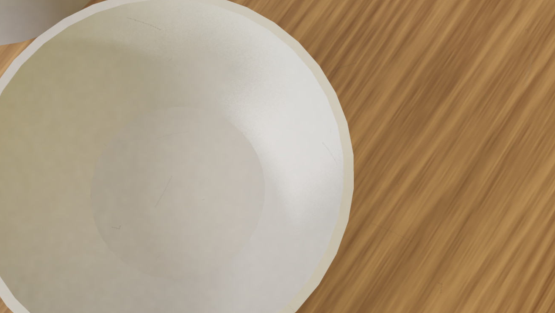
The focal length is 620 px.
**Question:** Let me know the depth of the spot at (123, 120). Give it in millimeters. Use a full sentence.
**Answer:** The depth of the spot at (123, 120) is 220mm.

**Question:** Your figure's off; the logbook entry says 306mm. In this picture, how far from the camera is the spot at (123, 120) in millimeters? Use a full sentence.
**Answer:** The camera is separated from the spot at (123, 120) by 306mm.

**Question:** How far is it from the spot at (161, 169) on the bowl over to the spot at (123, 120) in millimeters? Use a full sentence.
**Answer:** A straight line from the spot at (161, 169) on the bowl to the spot at (123, 120) would be 31mm long.

